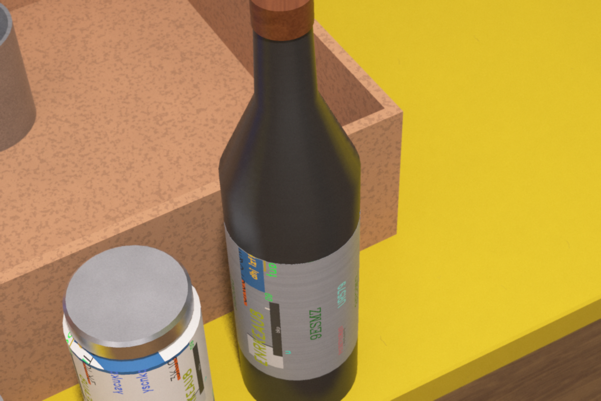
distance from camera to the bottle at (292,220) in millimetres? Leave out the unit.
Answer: 581
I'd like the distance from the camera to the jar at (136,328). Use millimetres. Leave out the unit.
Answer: 595
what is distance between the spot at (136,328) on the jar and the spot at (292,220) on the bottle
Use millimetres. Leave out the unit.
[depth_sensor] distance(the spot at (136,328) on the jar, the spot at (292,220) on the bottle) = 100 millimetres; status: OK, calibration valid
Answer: 100
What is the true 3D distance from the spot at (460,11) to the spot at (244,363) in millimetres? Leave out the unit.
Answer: 423
